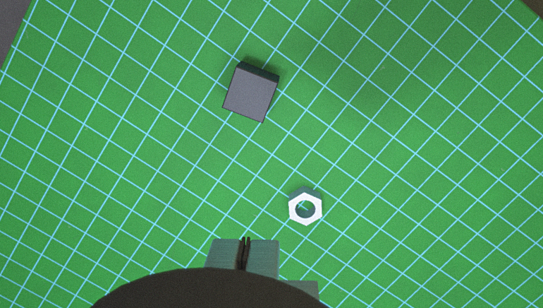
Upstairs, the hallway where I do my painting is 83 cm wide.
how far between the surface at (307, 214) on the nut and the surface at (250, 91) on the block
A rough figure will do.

~14 cm

